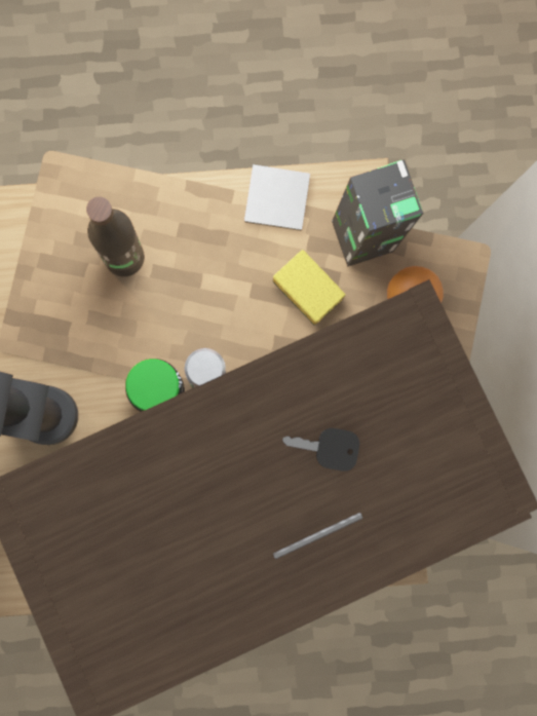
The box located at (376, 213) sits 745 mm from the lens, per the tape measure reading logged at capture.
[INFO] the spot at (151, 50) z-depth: 1523 mm
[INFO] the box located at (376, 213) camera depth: 745 mm
